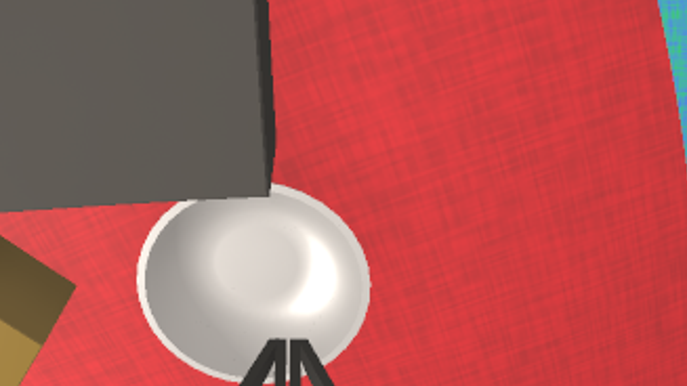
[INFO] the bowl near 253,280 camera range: 260 millimeters.
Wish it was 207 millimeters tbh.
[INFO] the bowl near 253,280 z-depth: 260 millimeters.
